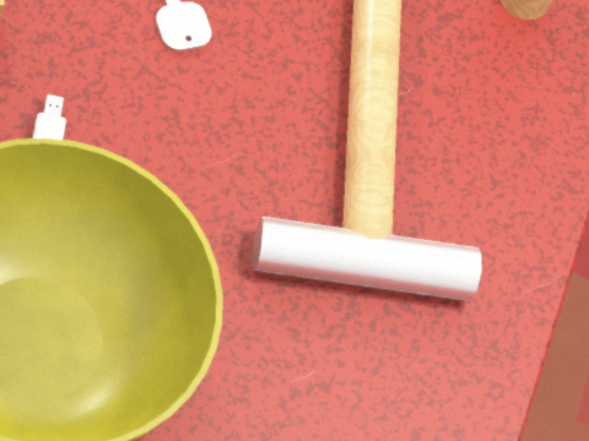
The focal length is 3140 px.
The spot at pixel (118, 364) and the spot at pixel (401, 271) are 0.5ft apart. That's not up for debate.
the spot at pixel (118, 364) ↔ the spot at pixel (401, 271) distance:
0.5ft.
